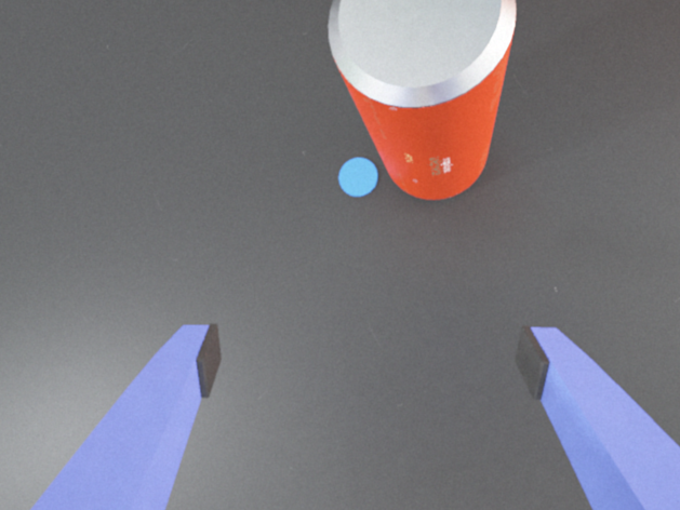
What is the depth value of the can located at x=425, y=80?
141 millimeters
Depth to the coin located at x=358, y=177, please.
279 millimeters
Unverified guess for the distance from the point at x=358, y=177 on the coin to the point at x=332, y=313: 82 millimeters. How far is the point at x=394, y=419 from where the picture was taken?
264 millimeters
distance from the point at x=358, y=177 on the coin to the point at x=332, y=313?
75 millimeters
